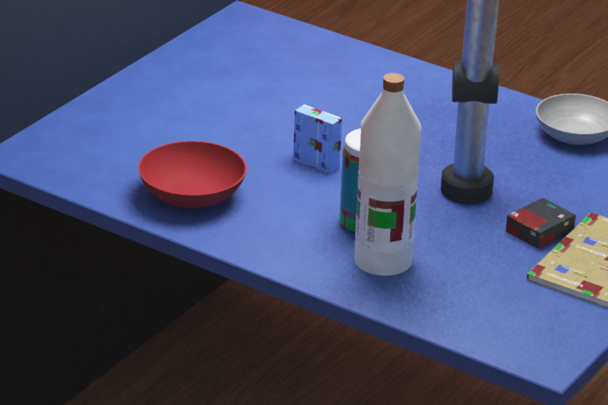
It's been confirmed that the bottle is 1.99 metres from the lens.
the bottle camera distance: 1.99 metres
